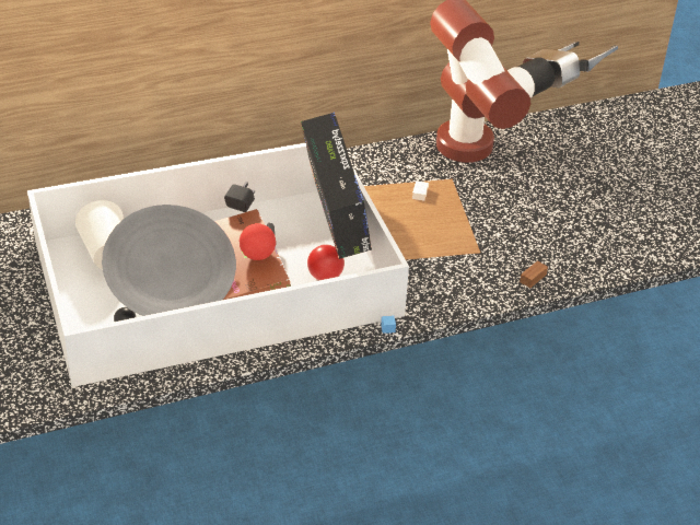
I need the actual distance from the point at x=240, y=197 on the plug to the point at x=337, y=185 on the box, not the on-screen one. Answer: I'd say 0.8 feet.
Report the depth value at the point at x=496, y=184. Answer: 8.7 feet.
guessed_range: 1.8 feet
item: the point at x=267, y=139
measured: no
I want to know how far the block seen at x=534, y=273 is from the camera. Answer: 8 feet or so.
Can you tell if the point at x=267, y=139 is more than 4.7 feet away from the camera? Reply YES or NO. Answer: YES
